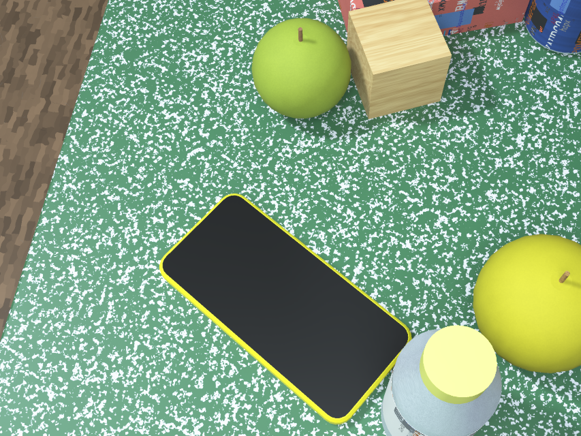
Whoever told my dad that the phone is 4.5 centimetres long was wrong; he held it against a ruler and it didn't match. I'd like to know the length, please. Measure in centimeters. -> 14.1 centimetres.
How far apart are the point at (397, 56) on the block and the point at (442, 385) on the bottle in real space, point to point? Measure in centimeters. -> 22 centimetres.
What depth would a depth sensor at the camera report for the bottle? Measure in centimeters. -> 31.8 centimetres.
